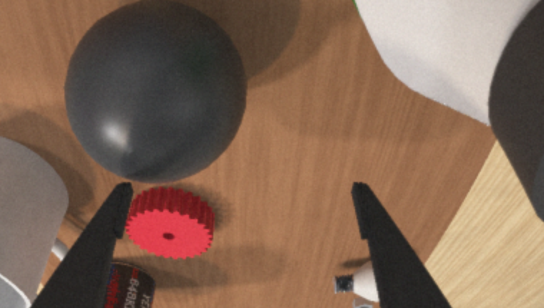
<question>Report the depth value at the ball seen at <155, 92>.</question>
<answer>The scene depth at the ball seen at <155, 92> is 111 millimetres.</answer>
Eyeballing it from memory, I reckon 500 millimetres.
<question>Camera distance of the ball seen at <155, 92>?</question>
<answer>The ball seen at <155, 92> sits 111 millimetres from the camera.</answer>
